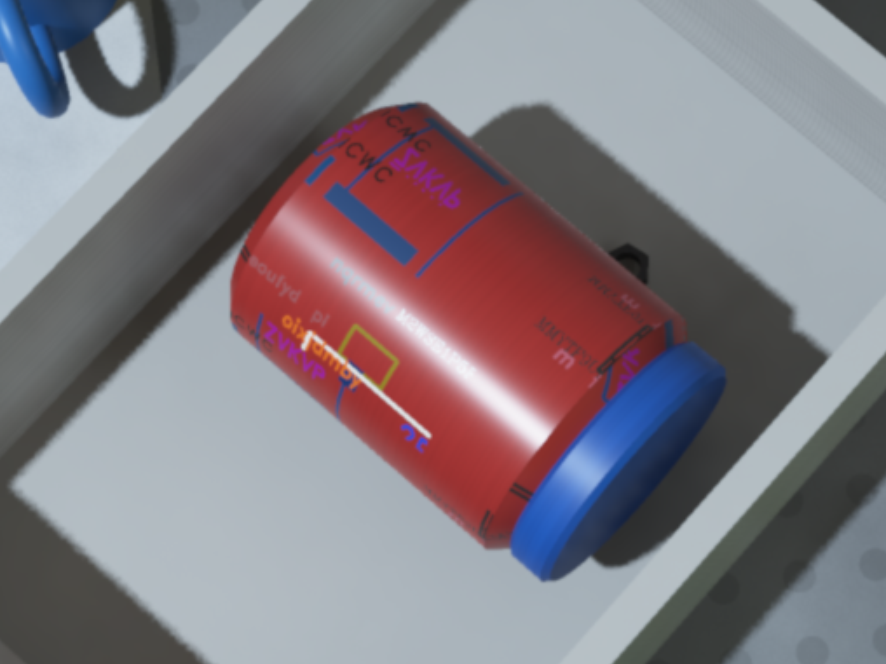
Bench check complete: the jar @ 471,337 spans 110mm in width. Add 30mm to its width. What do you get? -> 140mm
